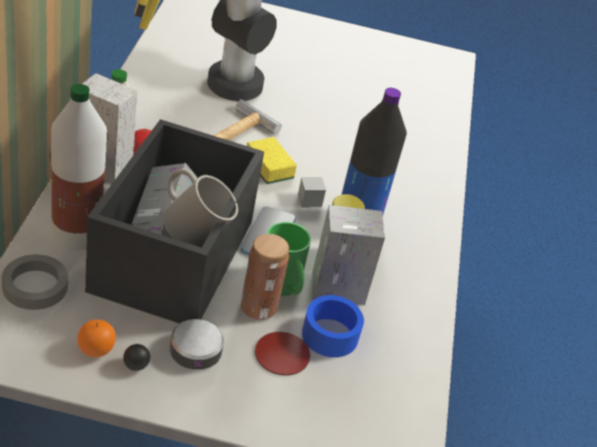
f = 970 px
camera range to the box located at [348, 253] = 5.4 feet
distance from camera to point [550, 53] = 13.6 feet
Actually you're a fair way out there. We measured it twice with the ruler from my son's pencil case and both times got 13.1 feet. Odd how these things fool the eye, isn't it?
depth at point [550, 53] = 13.1 feet
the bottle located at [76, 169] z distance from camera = 5 feet
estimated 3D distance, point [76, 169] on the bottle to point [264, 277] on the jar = 1.1 feet
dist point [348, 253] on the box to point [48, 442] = 3.3 feet
